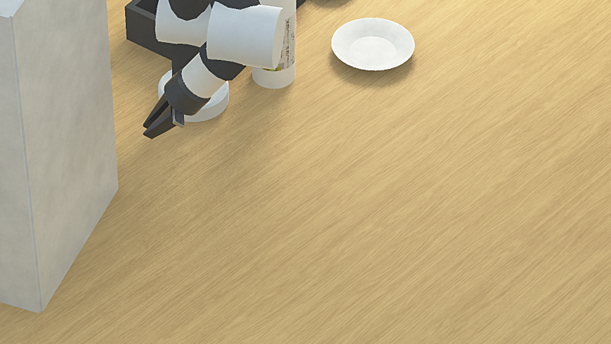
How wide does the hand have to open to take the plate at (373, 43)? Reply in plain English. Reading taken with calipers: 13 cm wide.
The true width of the plate at (373, 43) is 13 cm.
